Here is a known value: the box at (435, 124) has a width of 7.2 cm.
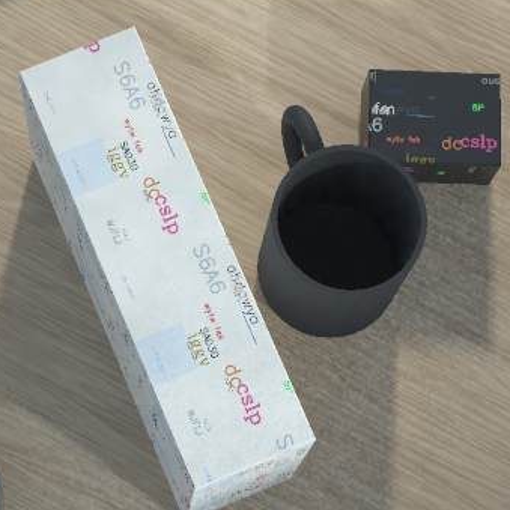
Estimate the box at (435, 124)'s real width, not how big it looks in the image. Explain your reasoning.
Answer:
Real size ≈ 7.2 cm (given)
So the width is 7.2 cm.
